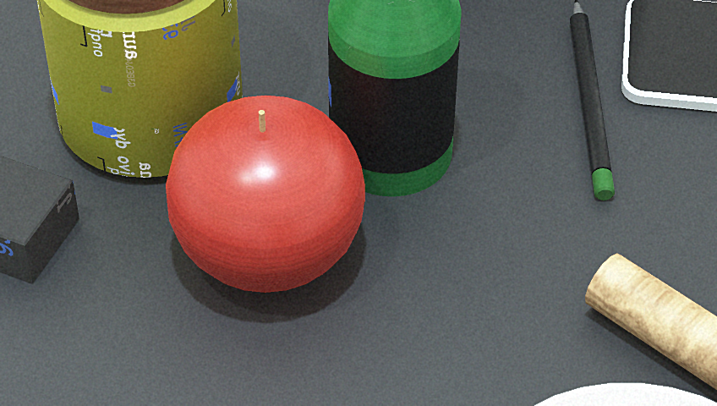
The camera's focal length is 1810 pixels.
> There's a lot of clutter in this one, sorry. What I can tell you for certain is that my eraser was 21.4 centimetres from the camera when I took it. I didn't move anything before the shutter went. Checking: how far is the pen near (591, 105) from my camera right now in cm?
82.2 centimetres
